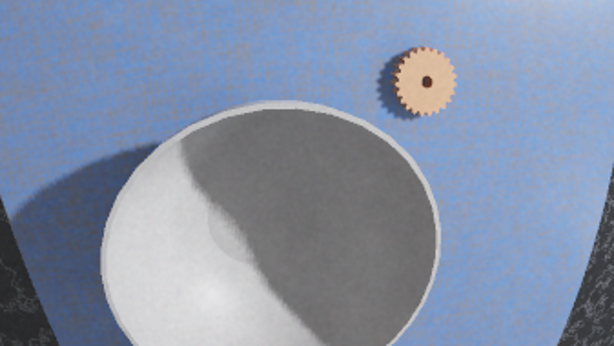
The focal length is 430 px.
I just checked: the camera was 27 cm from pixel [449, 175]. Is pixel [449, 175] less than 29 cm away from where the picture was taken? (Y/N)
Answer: Y
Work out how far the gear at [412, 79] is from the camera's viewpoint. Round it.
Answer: 23 cm
